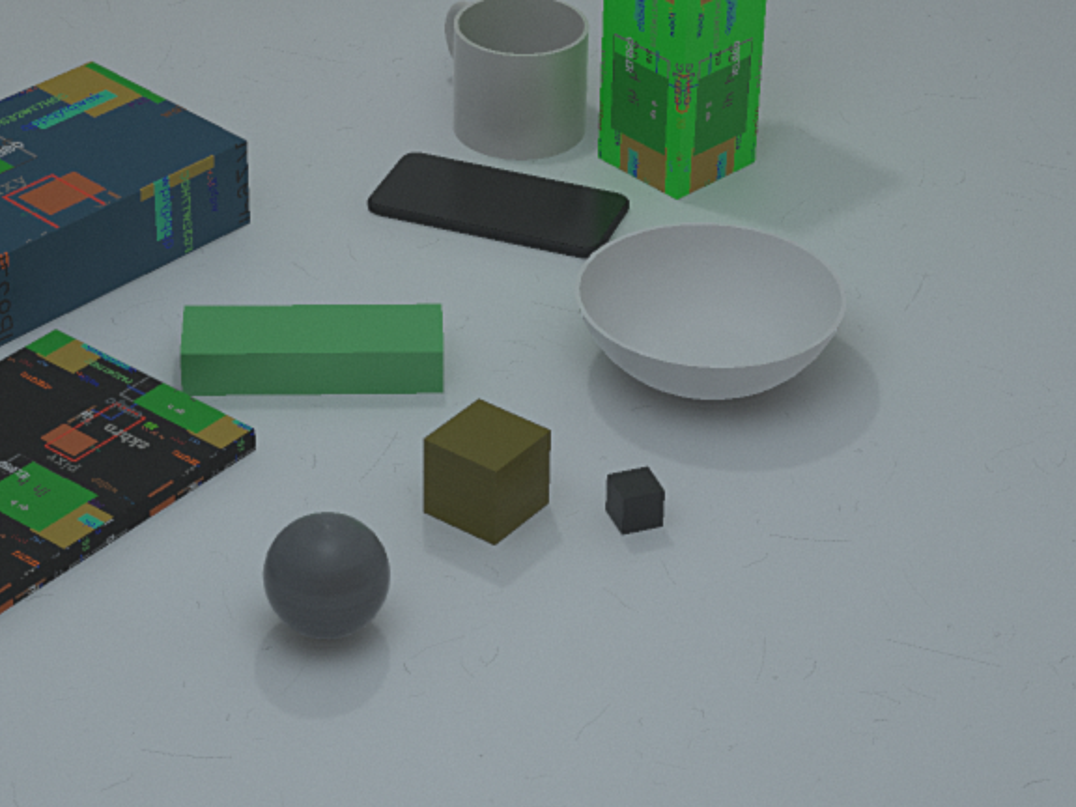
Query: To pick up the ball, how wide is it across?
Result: 0.06 m wide.
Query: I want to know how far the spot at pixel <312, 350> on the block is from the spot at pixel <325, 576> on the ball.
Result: About 0.25 m.
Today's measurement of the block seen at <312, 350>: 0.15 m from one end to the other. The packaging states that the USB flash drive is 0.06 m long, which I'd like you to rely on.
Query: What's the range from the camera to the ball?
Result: The depth is 1.53 m.
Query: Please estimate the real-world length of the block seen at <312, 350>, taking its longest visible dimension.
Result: The stated value is 0.15 m.
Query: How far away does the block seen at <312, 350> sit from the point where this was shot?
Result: 1.74 m from the camera.
